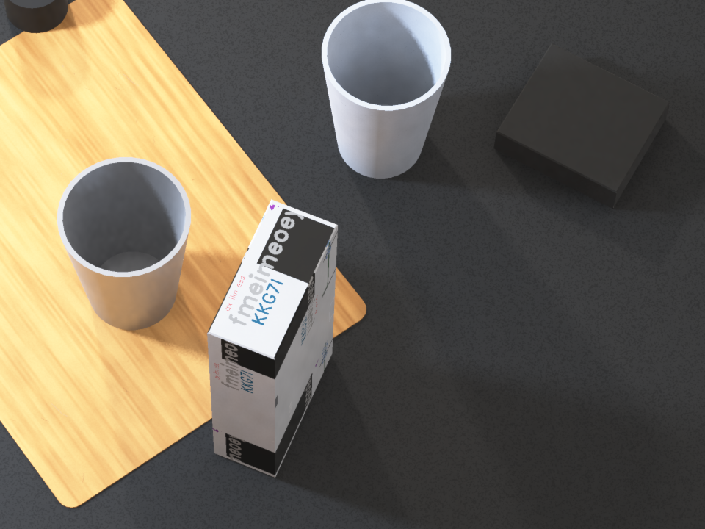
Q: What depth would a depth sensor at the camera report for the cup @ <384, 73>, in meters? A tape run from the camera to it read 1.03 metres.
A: 1.03 metres.
